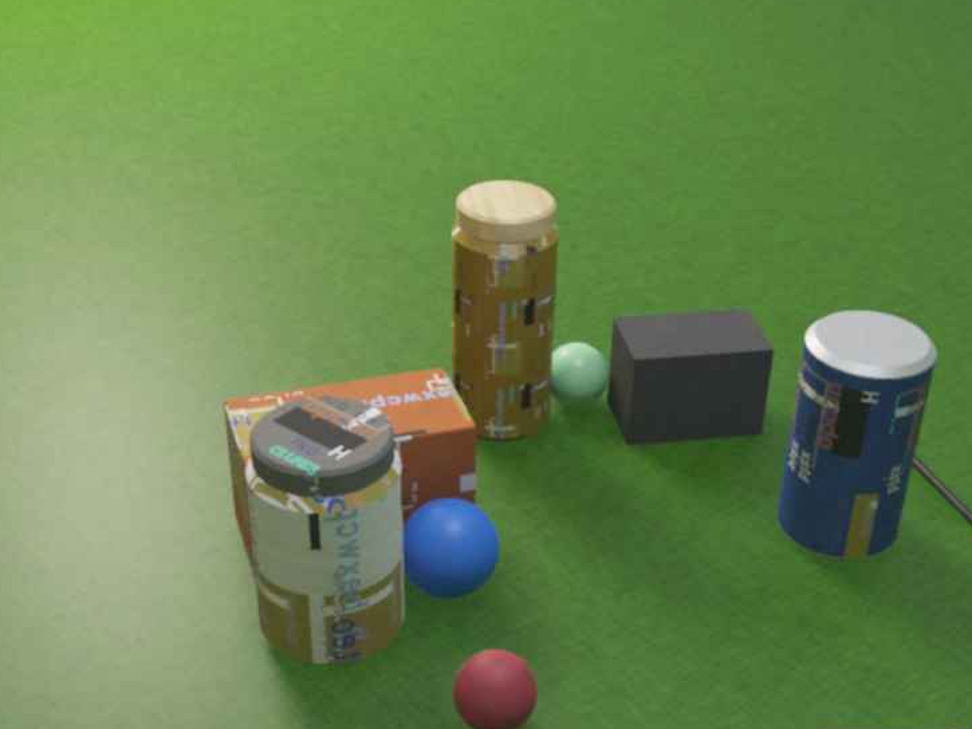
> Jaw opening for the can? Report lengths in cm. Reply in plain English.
About 6.4 centimetres.
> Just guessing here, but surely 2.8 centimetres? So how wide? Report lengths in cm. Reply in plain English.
6.4 centimetres
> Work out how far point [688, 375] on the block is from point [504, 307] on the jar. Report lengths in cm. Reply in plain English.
Estimated: 12 centimetres.
